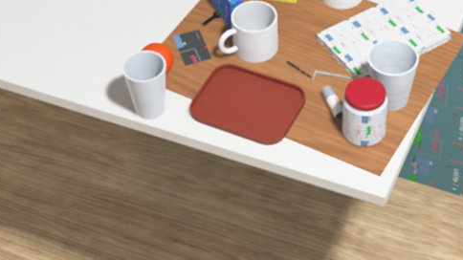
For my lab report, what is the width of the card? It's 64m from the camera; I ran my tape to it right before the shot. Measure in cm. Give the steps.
64m can't be right, so I'll go by the picture.
Depth: about 227.5 cm
Endpoints: (180, 52), (204, 42)
Apparent span = sqrt((204 - 180)^2 + (52 - 42)^2) = 26 px
Focal length: about 1170 px
True span = depth * apparent span / focal length = 227.5 * 26 / 1170 = 5.1 cm
